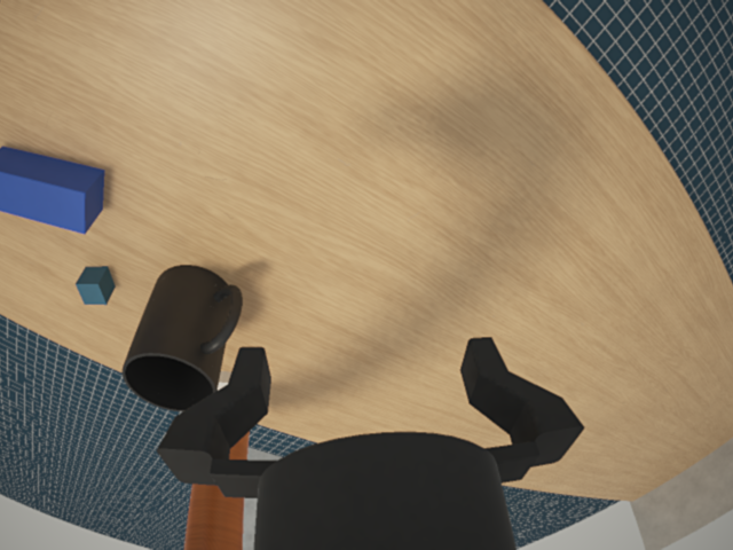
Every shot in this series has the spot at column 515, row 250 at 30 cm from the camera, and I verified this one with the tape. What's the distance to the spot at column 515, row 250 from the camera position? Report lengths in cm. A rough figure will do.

30 cm

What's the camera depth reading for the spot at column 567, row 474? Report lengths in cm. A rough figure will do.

Approximately 62 cm

